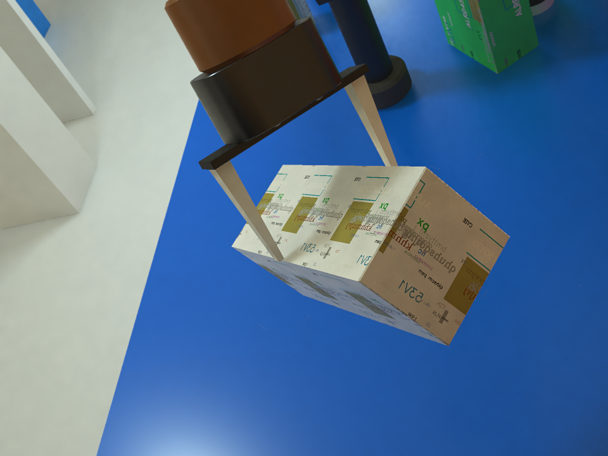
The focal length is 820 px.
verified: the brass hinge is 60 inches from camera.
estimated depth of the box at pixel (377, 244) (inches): 18
